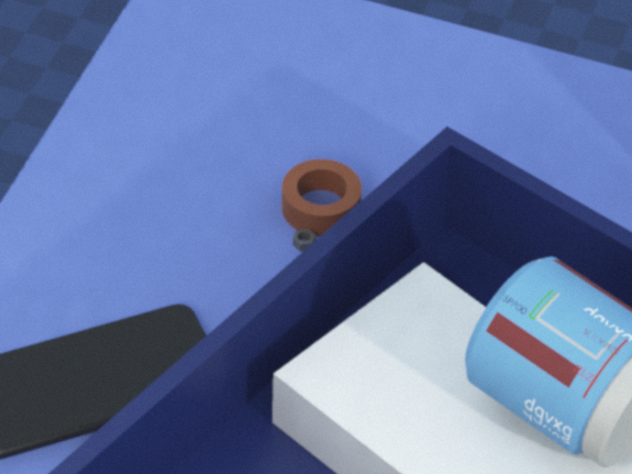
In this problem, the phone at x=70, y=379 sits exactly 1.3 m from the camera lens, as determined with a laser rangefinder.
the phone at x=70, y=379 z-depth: 1.3 m
